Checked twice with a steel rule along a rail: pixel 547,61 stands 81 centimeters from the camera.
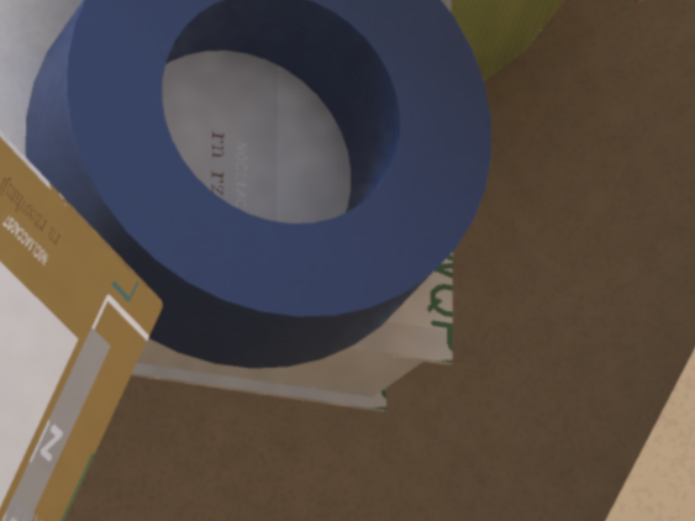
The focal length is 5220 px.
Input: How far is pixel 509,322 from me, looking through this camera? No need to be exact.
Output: 79 centimeters
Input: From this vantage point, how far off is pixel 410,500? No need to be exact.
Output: 78 centimeters
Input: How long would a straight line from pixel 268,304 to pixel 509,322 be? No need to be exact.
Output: 14 centimeters
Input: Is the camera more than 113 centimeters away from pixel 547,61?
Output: No
